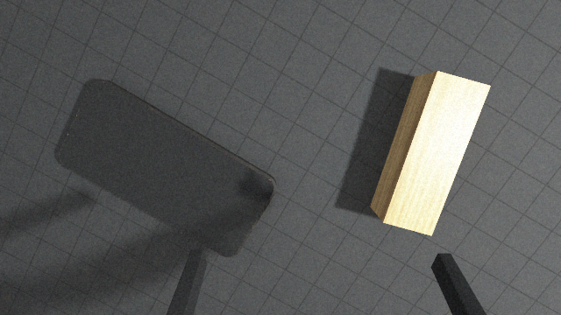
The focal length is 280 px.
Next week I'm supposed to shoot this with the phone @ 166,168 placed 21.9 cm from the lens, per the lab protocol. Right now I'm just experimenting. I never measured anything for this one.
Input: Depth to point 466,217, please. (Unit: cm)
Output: 20.7 centimeters
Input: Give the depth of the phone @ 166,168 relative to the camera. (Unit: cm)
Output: 20 centimeters
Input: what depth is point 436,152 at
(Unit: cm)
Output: 17.1 centimeters
